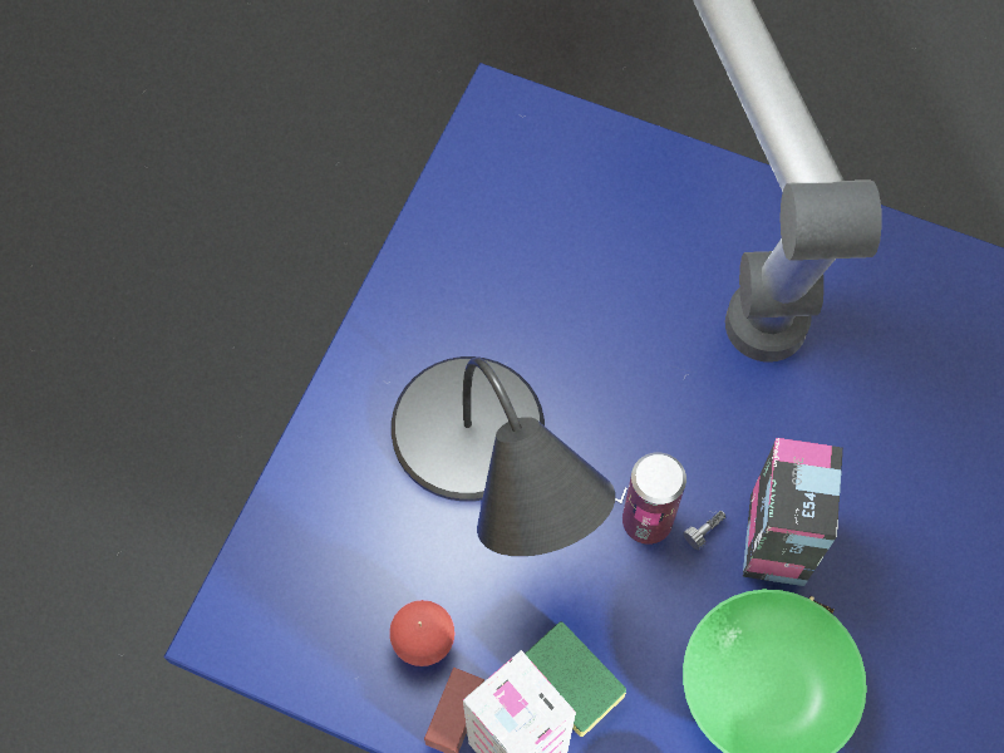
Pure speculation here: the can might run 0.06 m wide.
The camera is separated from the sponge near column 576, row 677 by 1.42 m.
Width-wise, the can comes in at 0.05 m.
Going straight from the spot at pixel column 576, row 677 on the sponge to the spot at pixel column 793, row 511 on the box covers 0.27 m.
